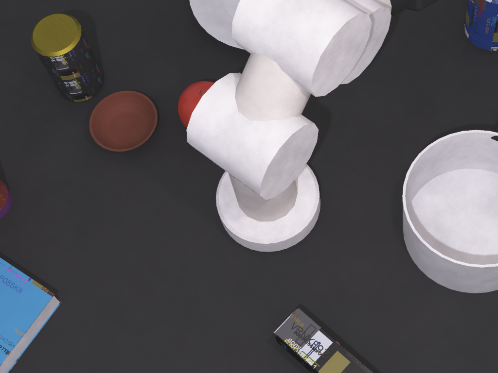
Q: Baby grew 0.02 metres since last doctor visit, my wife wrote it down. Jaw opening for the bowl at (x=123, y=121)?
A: 0.09 metres
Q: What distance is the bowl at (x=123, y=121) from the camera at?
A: 1.3 metres
